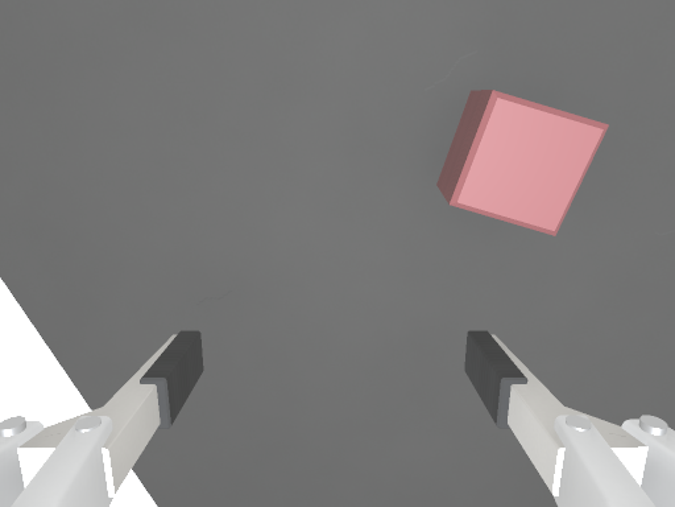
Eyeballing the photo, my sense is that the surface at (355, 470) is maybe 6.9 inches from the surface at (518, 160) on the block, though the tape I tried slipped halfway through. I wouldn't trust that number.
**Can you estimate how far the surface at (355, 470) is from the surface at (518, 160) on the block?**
5.6 inches

